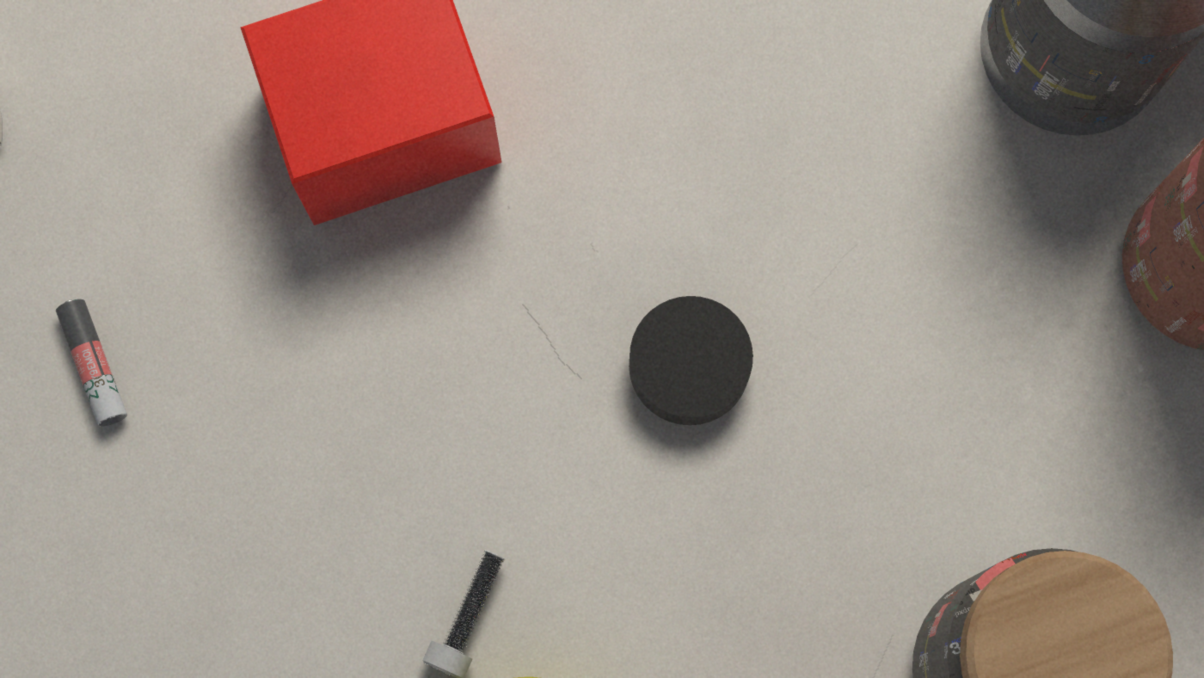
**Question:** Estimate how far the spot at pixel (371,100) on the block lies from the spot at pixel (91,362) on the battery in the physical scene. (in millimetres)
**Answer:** 135 millimetres

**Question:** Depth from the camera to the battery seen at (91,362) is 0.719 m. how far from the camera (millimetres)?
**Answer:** 719 millimetres

